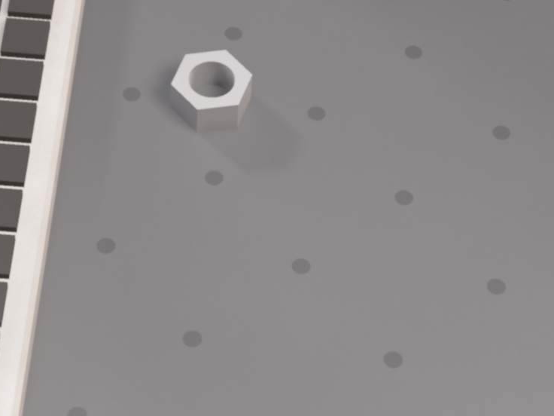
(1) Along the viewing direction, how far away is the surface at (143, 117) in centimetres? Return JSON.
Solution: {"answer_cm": 74.9}
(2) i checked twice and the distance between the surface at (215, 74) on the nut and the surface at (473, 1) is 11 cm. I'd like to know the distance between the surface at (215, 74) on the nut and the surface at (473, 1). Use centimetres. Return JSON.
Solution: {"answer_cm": 11}
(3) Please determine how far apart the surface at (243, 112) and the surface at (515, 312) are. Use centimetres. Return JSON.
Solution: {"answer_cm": 12.7}
